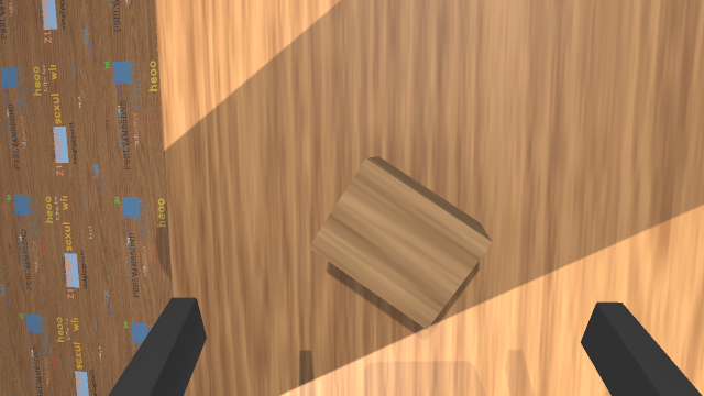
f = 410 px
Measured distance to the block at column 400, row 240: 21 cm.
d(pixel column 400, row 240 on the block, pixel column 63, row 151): 149 cm
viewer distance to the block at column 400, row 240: 21 cm
